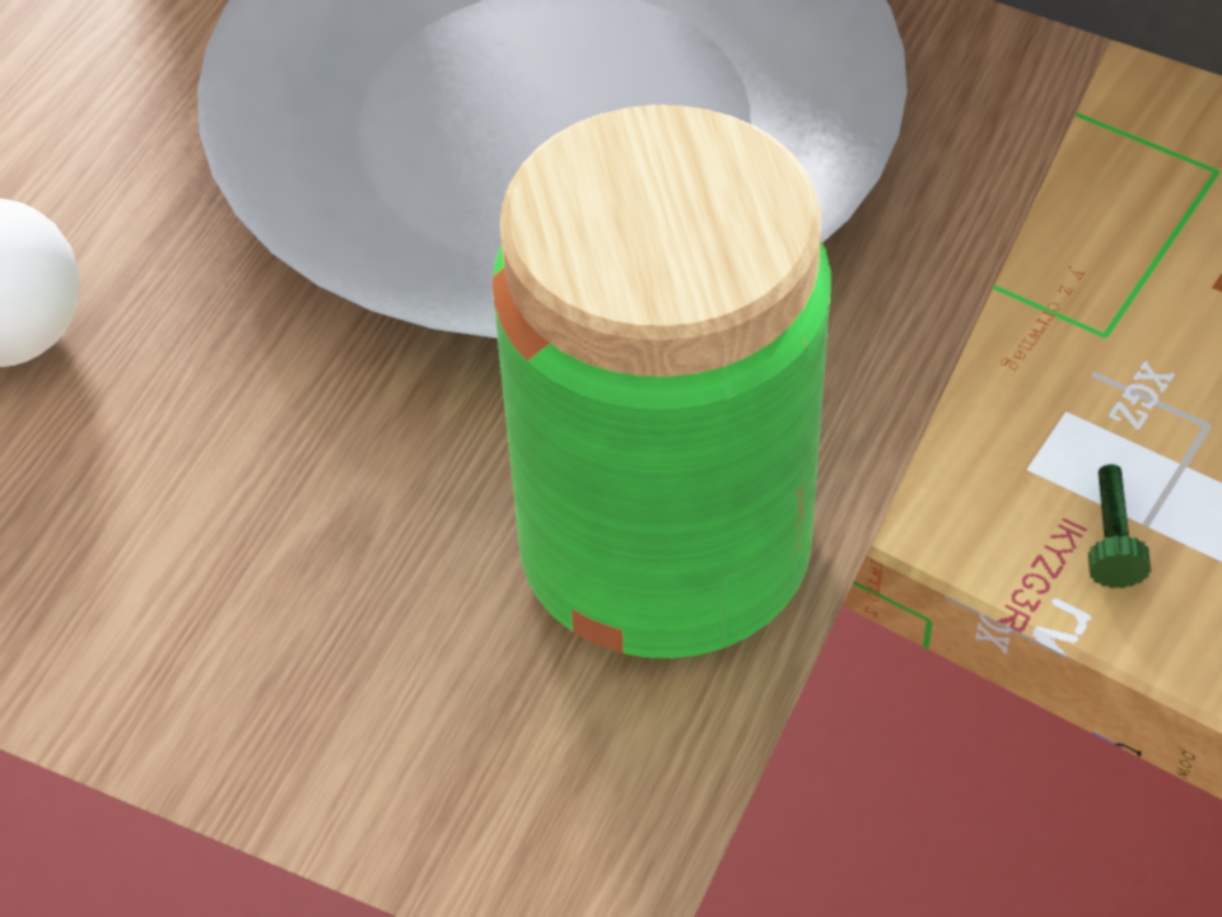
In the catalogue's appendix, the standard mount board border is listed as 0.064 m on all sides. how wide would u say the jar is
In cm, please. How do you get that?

Depth ≈ 47.6 cm
Opposite edges: (503, 382), (822, 382)
Span in pixels = 822 - 503 = 319 px
Focal length ≈ 2270 px
Actual span = depth × span in pixels / focal length = 47.6 × 319 / 2270 = 6.7 cm
